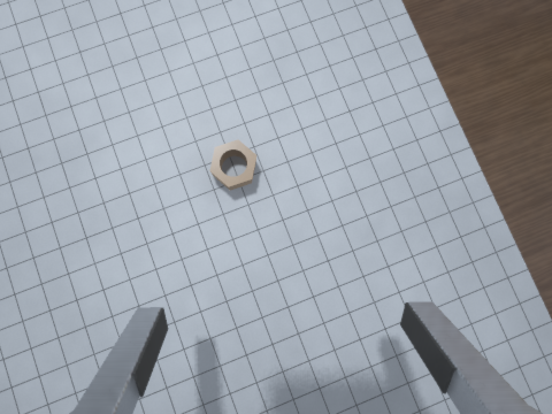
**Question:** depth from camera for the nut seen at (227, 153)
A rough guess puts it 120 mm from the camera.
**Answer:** 160 mm.

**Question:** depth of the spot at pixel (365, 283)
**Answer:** 171 mm.

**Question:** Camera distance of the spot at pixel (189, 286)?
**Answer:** 159 mm.

